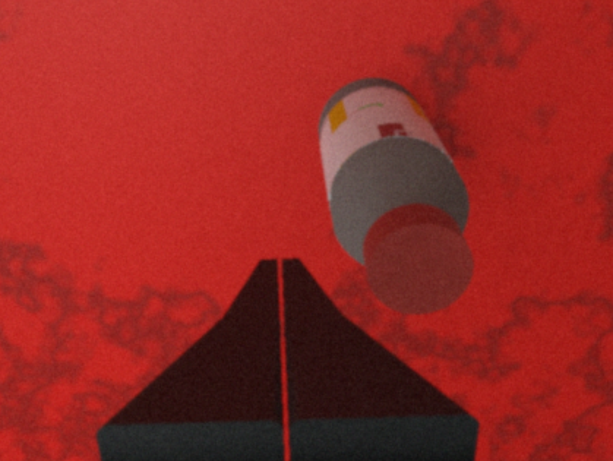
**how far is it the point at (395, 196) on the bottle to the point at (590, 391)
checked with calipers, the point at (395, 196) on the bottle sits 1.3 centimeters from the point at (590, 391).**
About 22.7 centimeters, going by the photo. Is 1.3 centimeters a typo?

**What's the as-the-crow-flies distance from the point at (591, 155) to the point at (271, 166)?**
14.1 centimeters

